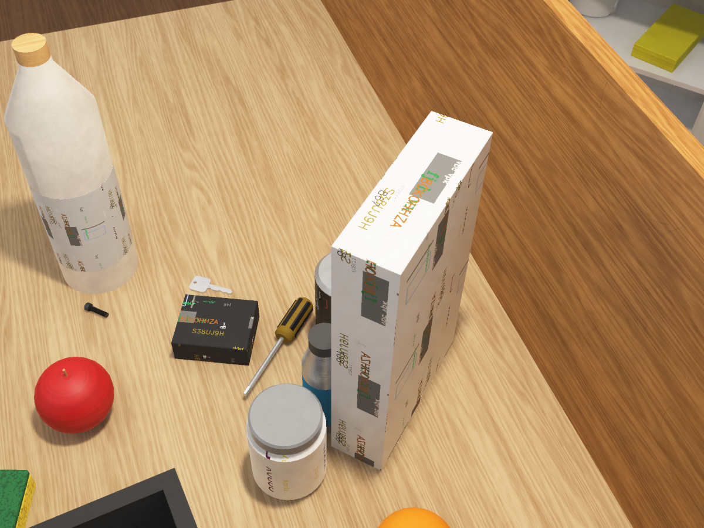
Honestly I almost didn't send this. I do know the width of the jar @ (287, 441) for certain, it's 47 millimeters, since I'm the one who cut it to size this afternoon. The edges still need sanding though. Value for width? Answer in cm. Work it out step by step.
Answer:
Physical size ≈ 4.7 cm, as given
No estimate is needed, so the answer is 4.7 cm.
